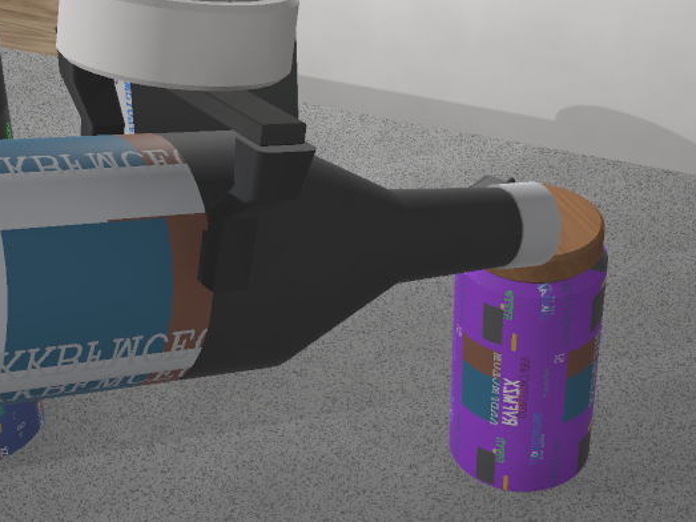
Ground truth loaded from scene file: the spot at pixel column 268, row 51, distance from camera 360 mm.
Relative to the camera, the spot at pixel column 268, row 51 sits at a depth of 360 mm.
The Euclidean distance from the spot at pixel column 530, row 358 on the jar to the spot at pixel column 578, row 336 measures 21 mm.
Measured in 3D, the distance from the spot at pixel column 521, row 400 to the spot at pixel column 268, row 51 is 293 mm.
